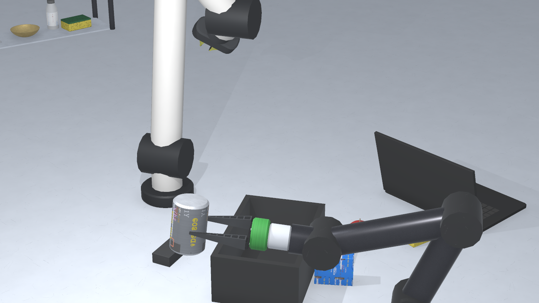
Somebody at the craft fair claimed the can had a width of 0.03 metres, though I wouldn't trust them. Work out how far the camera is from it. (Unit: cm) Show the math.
Actual span ≈ 7.3 cm
Edge pixels: (171, 223), (207, 226)
Span in the image = √((207 - 171)² + (226 - 223)²) = 36 px
Focal length ≈ 960 px
Depth = focal length · actual span / span in the image = 960 · 7.3 / 36 = 194.7 cm
